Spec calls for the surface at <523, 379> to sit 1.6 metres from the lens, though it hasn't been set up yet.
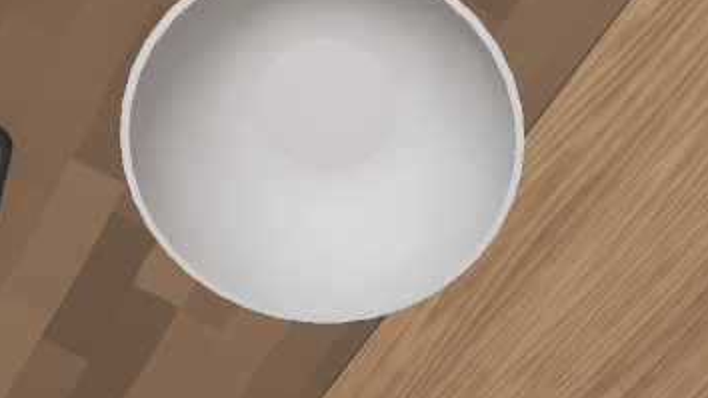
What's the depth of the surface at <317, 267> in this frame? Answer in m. That's 0.375 metres.
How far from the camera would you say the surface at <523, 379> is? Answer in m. I'd say 1.277 metres.
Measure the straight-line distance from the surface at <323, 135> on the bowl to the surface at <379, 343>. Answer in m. 0.903 metres
